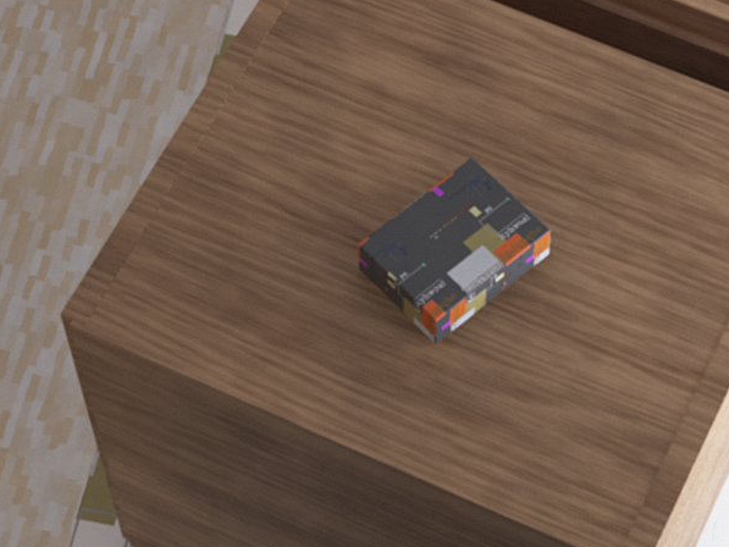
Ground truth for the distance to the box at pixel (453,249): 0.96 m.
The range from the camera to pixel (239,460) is 1.01 m.
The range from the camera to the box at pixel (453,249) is 0.96 m.
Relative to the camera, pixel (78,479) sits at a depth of 1.67 m.
